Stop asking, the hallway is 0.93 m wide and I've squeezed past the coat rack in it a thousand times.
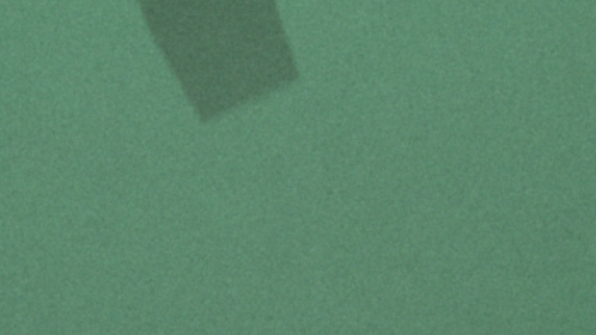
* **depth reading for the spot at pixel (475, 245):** 0.46 m
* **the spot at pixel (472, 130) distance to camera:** 0.413 m
